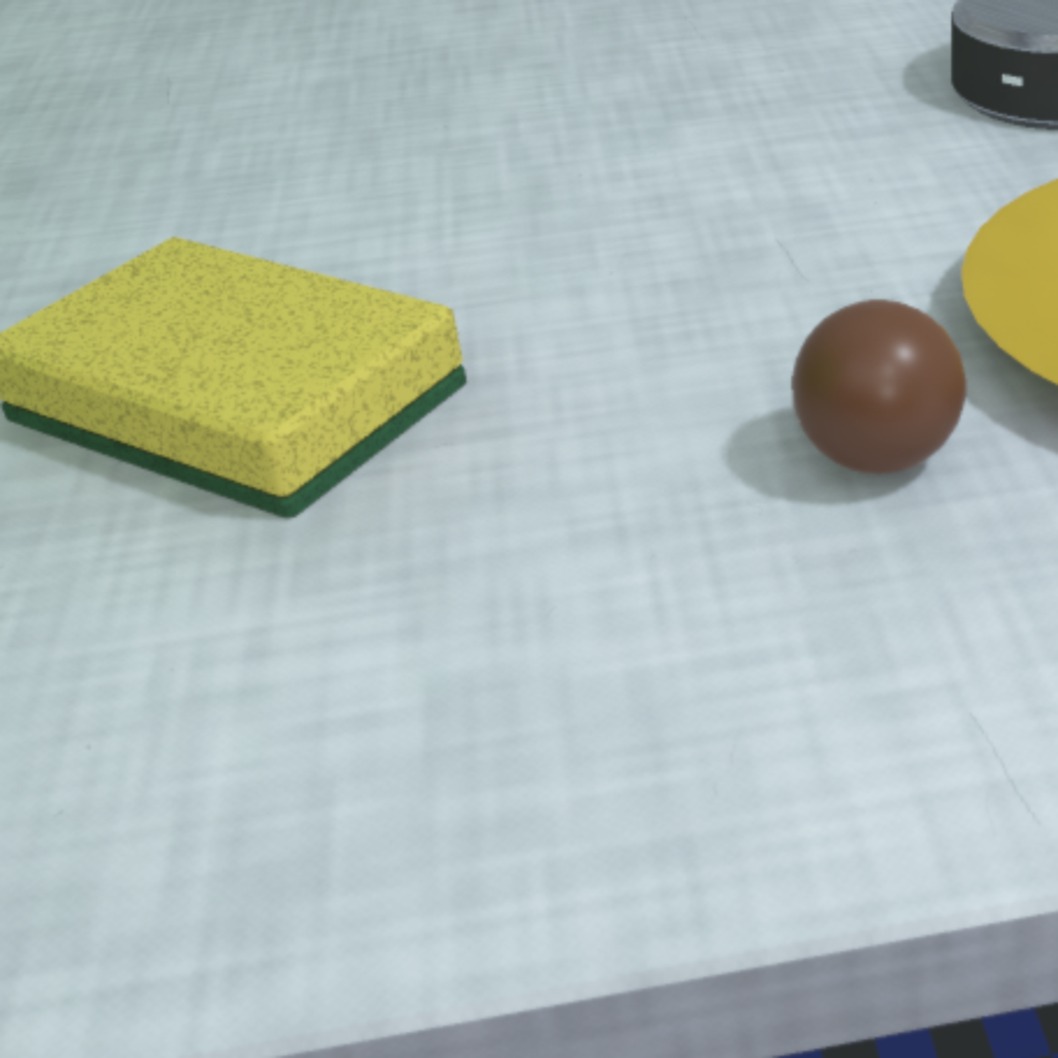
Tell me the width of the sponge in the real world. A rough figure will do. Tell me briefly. About 5 inches across.
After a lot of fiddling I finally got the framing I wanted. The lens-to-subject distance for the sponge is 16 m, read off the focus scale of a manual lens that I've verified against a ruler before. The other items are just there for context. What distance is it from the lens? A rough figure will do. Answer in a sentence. That 16 m doesn't fit this picture. I'd estimate 16 inches.
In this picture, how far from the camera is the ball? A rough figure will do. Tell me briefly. About 14 inches.
